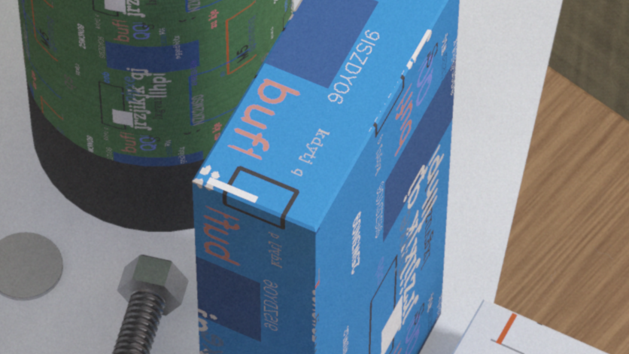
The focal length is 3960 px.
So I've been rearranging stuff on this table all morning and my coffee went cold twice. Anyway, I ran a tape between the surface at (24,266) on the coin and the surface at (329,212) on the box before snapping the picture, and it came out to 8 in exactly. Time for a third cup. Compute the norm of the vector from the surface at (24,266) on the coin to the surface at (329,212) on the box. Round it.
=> 8 in
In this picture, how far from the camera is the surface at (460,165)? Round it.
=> 46 in
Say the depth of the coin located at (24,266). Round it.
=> 45 in
